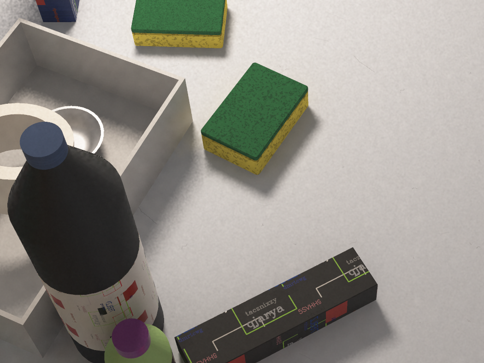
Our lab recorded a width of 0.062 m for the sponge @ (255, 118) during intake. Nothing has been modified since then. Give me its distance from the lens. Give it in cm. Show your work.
Real span ≈ 6.2 cm (as stated)
Endpoints: (226, 96), (284, 138)
Apparent span = √((284 − 226)² + (138 − 96)²) = 72 px
Focal length ≈ 1000 px
Distance from the camera = focal length × real span ÷ apparent span = 1000 × 6.2 ÷ 72 = 86.1 cm
